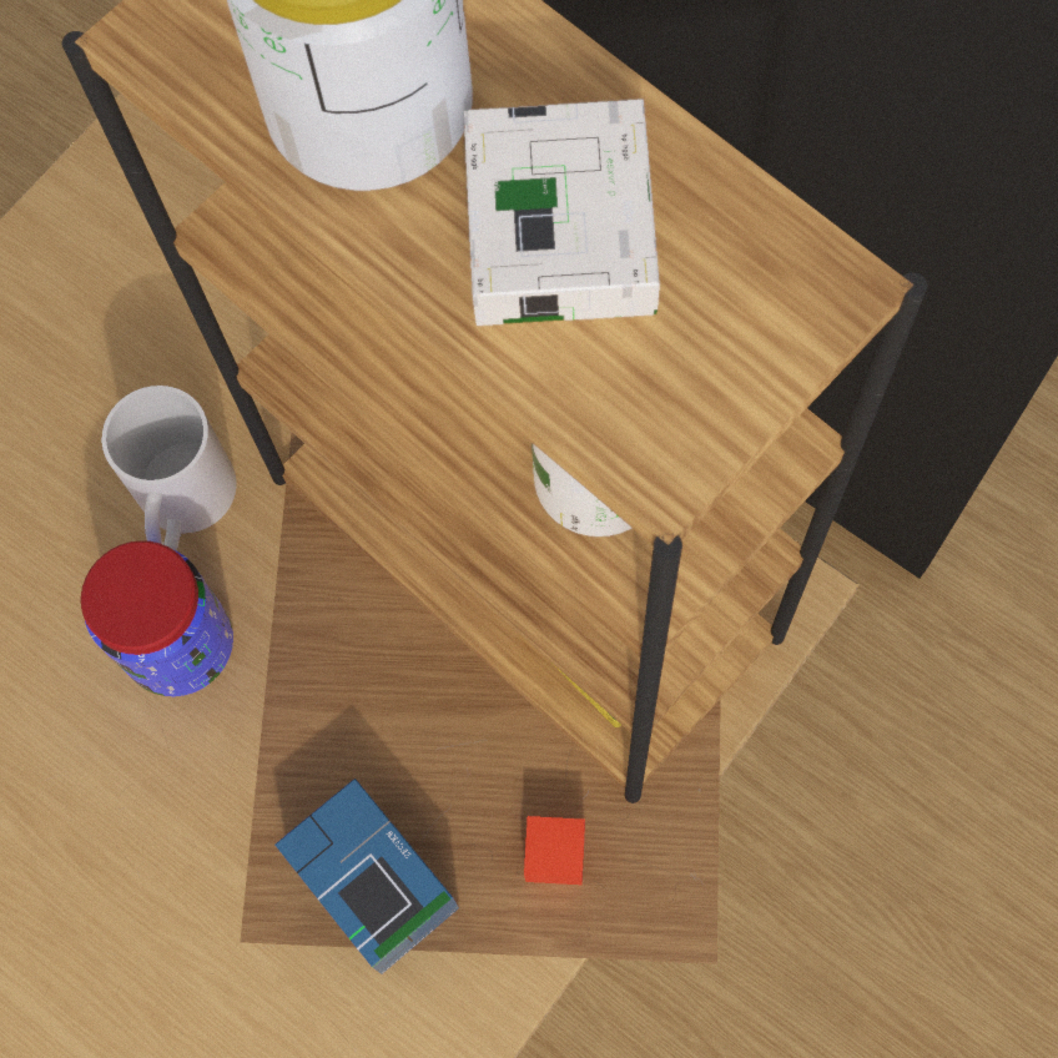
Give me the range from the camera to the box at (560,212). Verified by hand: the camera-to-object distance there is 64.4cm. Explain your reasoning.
Distance = 64.4 cm (given)
There's nothing to calculate: the depth is 64.4 cm.
